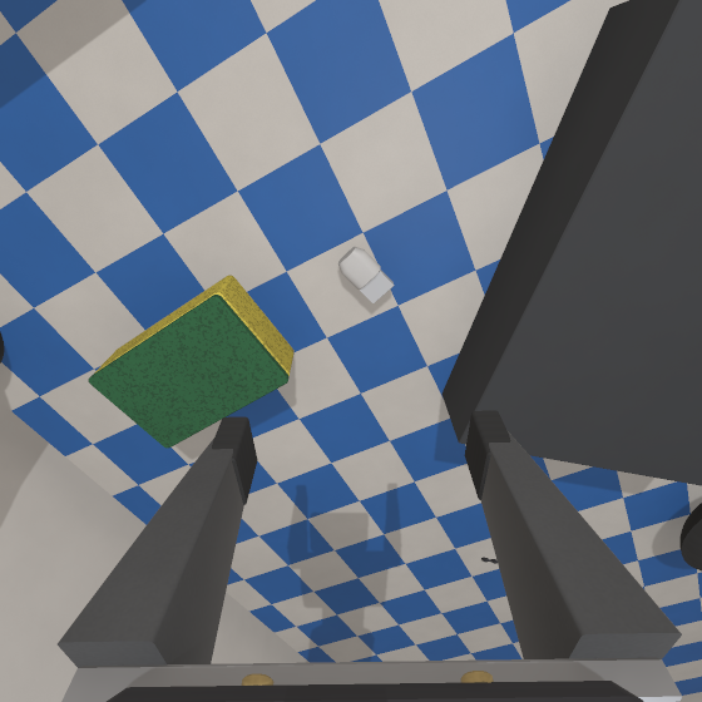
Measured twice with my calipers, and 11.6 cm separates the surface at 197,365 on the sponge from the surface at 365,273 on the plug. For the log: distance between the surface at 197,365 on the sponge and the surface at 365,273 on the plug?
11.6 cm
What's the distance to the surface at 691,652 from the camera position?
Roughly 52.2 cm
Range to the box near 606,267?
Roughly 20.2 cm
